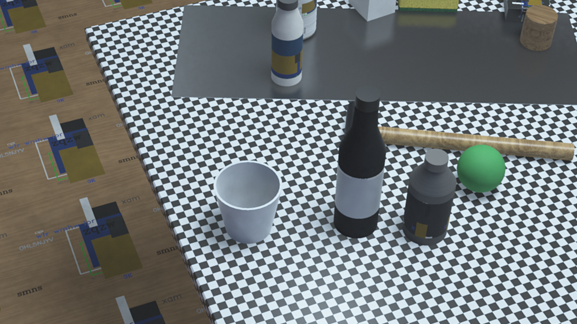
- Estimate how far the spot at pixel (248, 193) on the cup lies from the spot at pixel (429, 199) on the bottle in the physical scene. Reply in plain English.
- approx 0.25m
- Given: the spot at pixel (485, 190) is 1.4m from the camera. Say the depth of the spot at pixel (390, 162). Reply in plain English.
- Depth: 1.47m.
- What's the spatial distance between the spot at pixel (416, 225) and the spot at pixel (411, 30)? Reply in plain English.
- Straight line: 0.47m.
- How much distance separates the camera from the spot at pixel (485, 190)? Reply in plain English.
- It's 1.4m away.
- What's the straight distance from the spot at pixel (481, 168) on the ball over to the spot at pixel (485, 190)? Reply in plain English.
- It comes to 0.04m.
